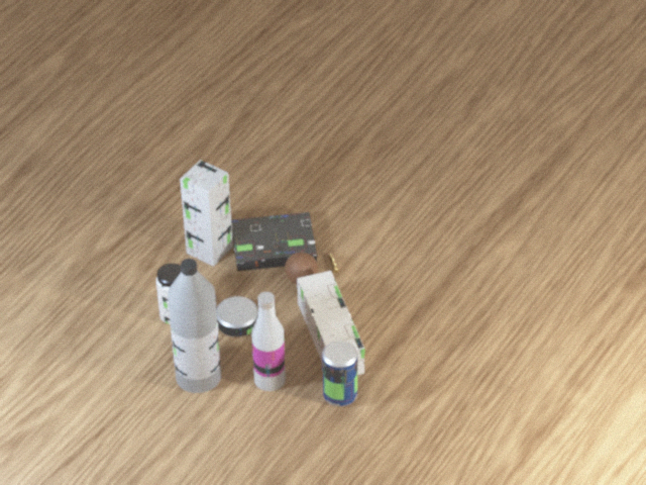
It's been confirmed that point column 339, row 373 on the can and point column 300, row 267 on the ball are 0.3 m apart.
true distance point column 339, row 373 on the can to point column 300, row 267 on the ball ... 0.3 m.
